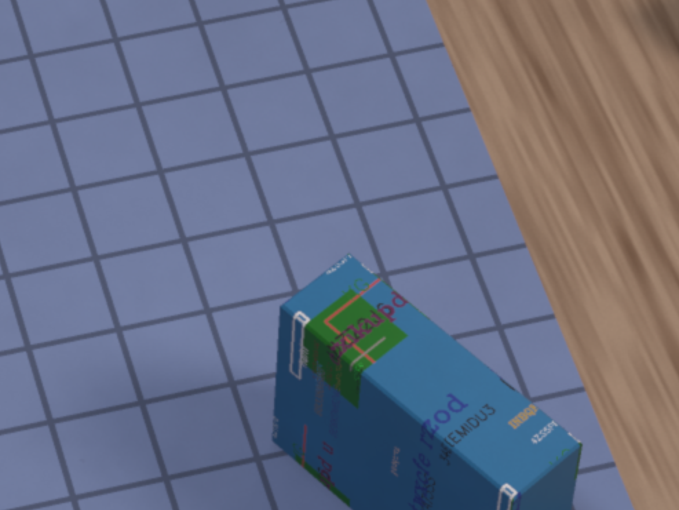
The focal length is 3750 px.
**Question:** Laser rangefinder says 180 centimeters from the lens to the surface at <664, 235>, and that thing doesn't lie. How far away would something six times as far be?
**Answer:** 1080 centimeters

